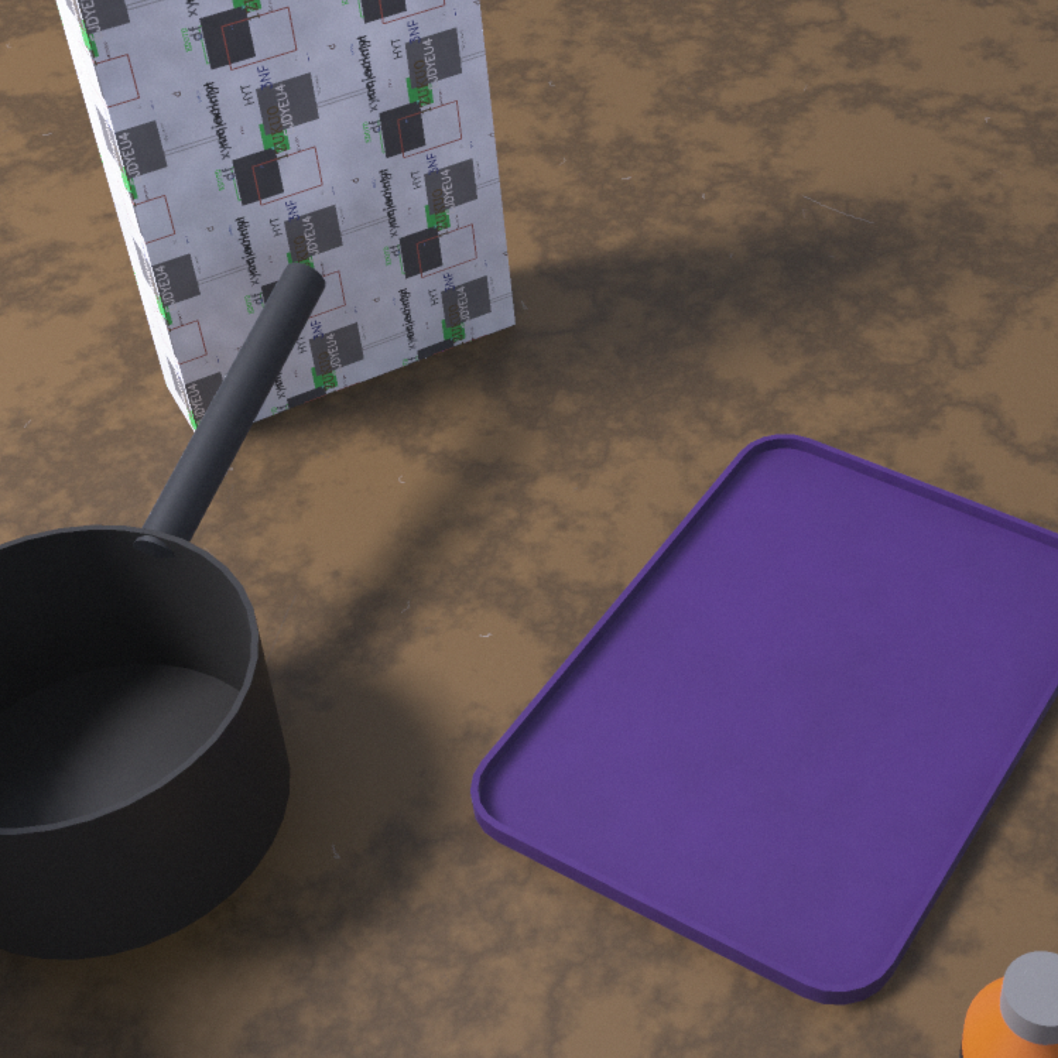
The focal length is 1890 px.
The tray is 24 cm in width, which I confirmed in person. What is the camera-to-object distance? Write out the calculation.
Physical span = 24.0 cm (given)
Endpoints: (622, 593), (989, 809)
Span in pixels = sqrt((989 - 622)^2 + (809 - 593)^2) = 426 px
Depth = focal length * physical span / span in pixels = 1890 * 24.0 / 426 = 106.5 cm
